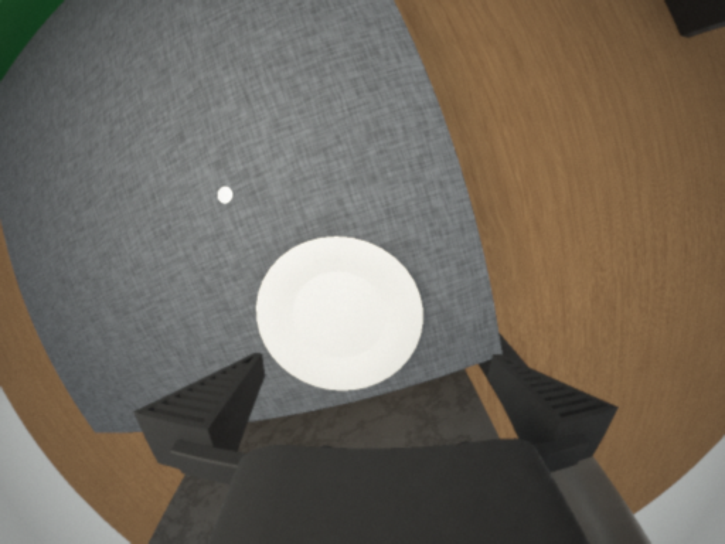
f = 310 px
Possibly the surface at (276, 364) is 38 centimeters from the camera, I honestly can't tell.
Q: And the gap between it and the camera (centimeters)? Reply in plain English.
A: Its depth is about 45.5 centimetres.
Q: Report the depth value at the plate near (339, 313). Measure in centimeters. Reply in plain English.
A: It's 42.6 centimetres away.
